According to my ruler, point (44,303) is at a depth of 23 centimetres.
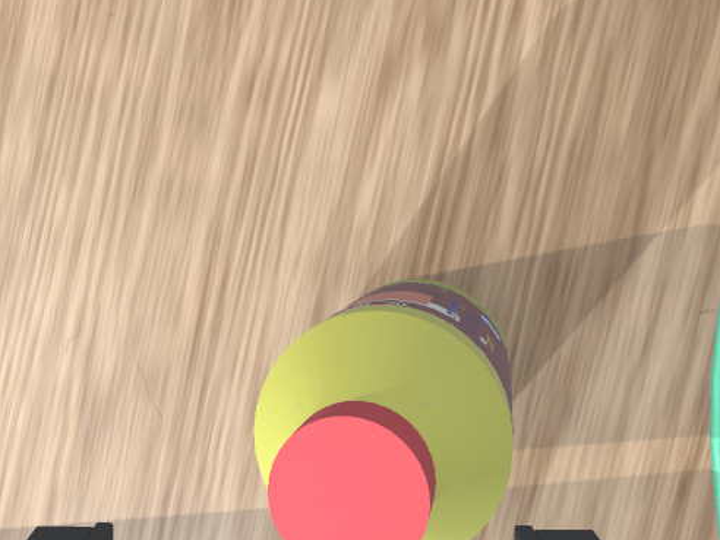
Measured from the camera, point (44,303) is 23 centimetres away.
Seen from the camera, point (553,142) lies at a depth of 21 centimetres.
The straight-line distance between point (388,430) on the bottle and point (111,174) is 14 centimetres.
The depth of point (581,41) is 20 centimetres.
